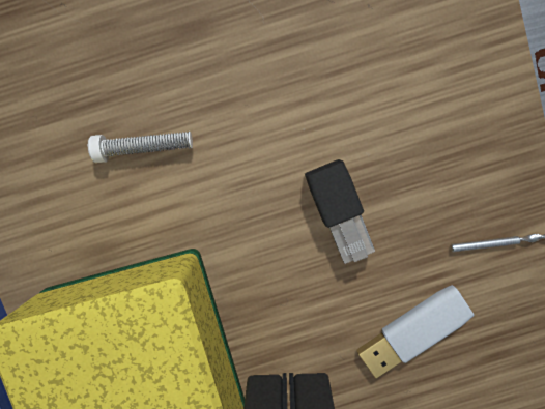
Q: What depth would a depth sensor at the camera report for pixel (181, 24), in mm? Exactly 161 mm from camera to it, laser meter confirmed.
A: The depth is 161 mm.
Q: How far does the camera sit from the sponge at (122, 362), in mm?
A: The camera is 139 mm from the sponge at (122, 362).
